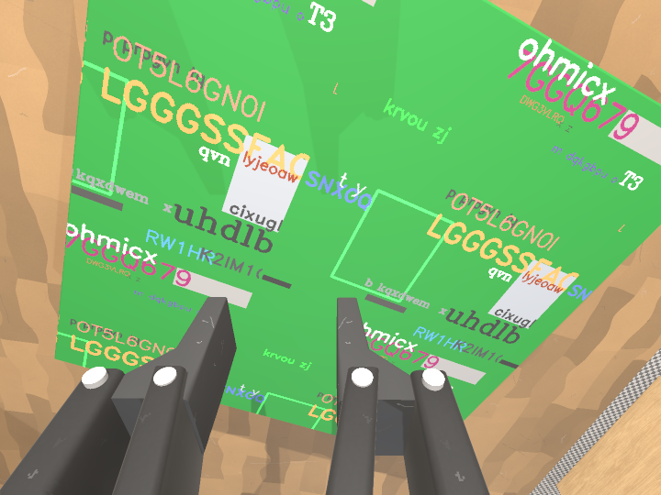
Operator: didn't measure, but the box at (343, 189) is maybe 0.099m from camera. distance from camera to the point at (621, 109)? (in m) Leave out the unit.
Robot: 0.115
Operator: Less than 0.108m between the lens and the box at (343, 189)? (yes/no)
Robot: no
